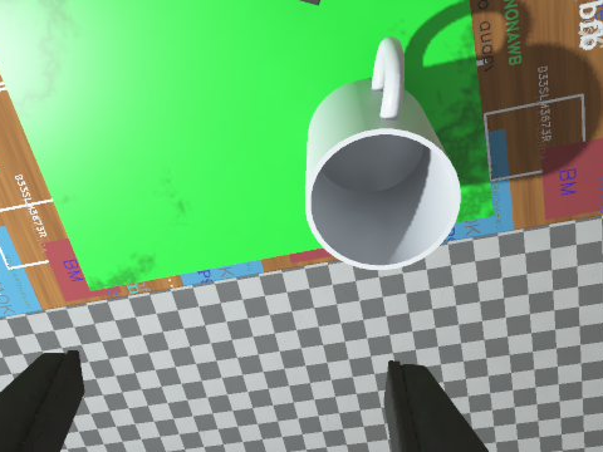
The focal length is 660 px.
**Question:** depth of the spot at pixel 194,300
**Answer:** 148.6 cm

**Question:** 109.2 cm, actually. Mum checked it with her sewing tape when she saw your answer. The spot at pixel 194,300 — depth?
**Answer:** 109.2 cm

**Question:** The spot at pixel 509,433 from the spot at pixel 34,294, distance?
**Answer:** 103.2 cm

